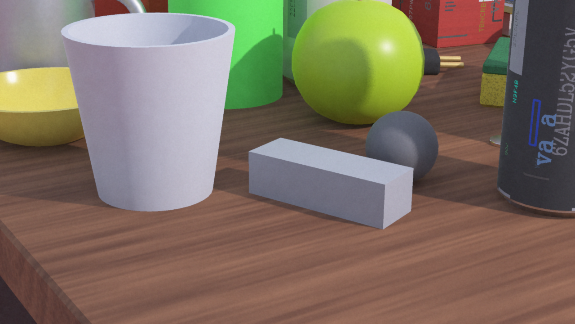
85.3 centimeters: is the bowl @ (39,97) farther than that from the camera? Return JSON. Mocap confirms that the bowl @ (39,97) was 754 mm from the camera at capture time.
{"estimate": false}
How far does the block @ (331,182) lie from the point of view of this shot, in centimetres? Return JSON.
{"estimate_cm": 56.3}
